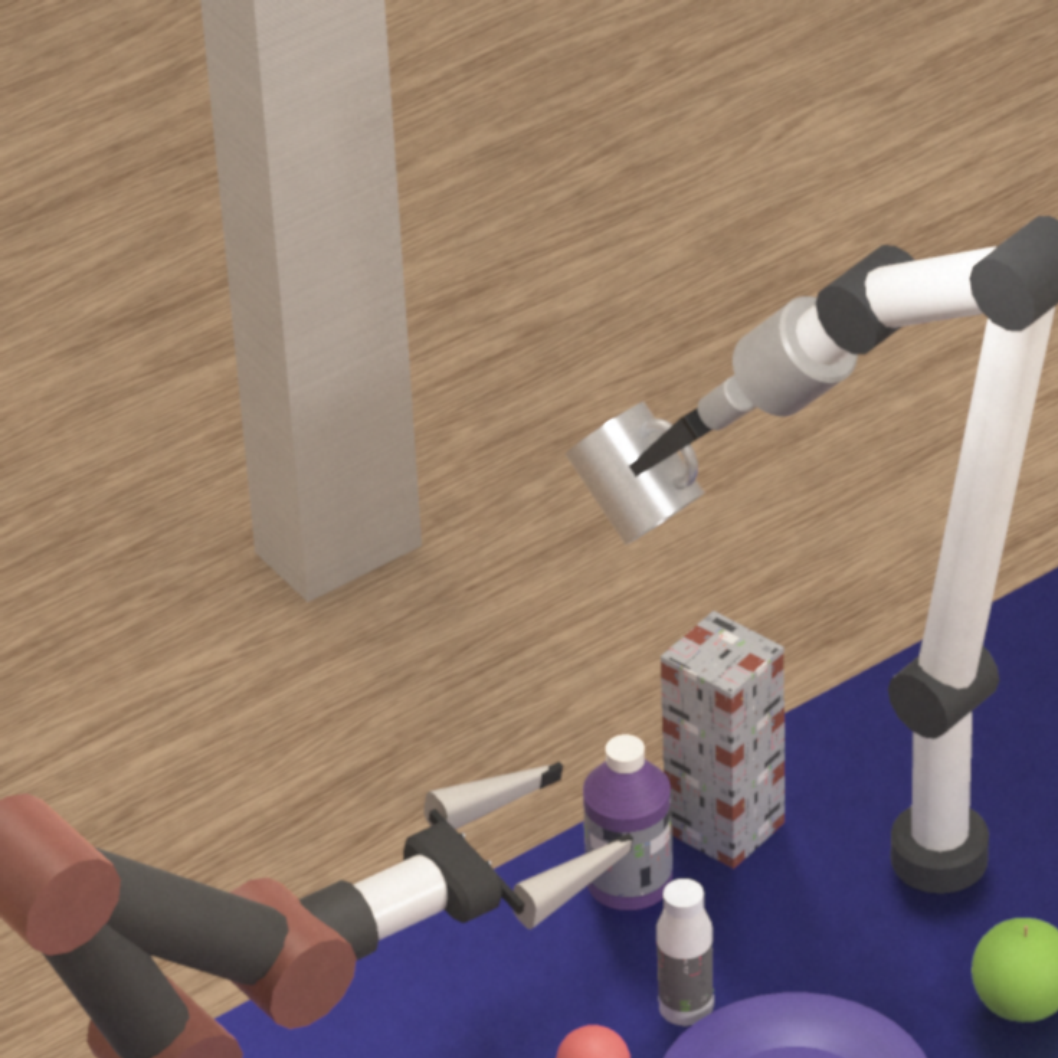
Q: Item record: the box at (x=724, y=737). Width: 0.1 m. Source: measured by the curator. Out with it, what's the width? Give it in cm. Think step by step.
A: Physical size ≈ 10.0 cm, as given
Answer: 10.0 cm
